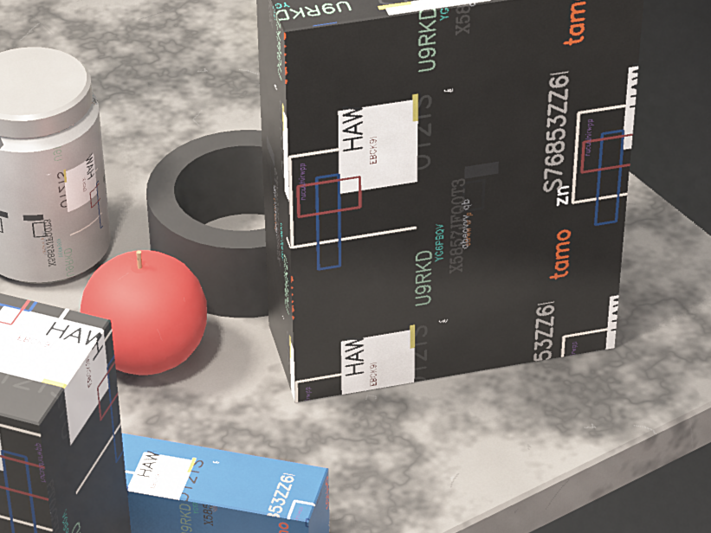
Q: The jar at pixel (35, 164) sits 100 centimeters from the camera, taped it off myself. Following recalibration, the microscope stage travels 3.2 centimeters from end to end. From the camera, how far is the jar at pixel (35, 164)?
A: 100 centimeters
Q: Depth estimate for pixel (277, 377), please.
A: 99.8 centimeters
